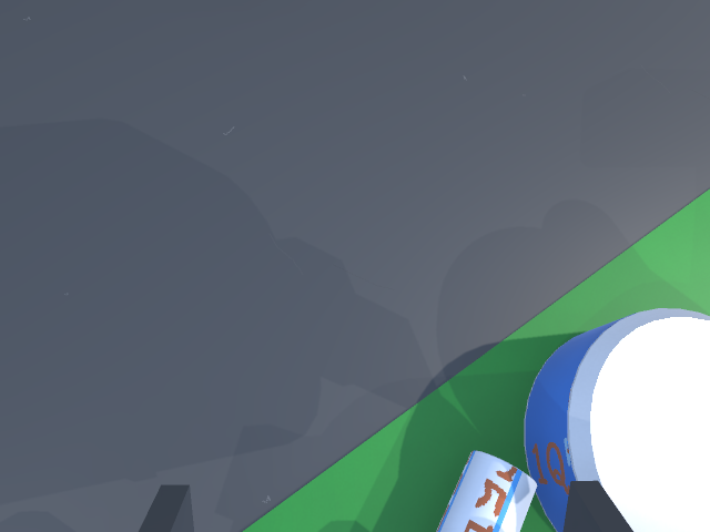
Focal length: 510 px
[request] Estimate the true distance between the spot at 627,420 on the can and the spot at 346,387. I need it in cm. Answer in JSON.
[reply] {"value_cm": 8.3}
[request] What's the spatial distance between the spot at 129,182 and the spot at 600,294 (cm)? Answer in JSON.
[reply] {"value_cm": 18}
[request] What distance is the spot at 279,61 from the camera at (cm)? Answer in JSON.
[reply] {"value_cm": 21}
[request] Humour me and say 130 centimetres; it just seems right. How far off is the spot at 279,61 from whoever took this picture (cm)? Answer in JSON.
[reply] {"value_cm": 21}
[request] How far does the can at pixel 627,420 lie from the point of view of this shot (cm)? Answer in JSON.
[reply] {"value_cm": 14.5}
